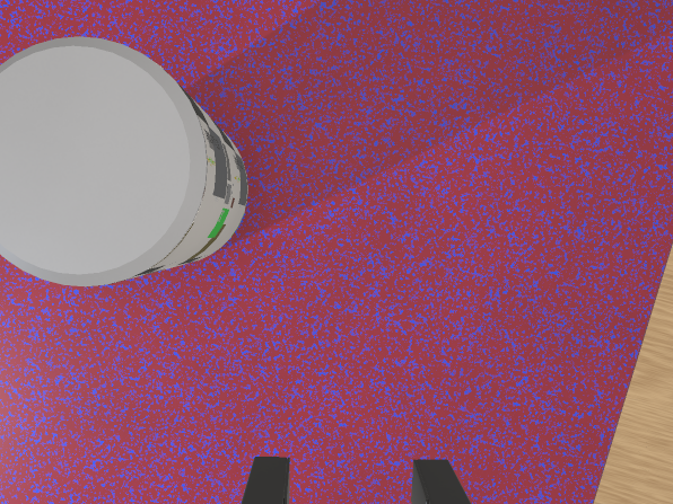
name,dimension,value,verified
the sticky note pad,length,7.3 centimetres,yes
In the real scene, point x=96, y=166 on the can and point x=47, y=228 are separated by 2.3 centimetres, point to point.
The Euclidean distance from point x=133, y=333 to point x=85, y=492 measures 8.5 centimetres.
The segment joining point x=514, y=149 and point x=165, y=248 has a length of 18.4 centimetres.
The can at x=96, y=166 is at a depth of 15.8 centimetres.
